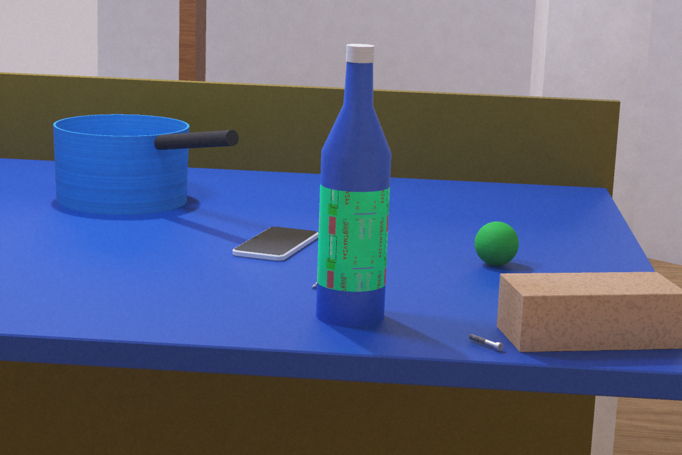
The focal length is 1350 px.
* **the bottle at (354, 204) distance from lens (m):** 1.44
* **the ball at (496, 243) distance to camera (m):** 1.71
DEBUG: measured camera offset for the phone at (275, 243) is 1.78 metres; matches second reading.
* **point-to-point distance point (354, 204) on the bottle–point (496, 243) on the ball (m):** 0.33
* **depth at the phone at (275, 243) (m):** 1.78
